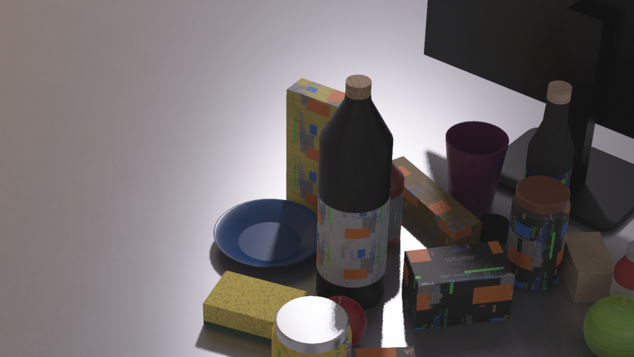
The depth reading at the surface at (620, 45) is 1.7 meters.
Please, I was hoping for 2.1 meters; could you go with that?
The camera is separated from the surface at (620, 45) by 1.7 meters.
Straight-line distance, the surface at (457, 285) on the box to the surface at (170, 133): 0.6 meters.
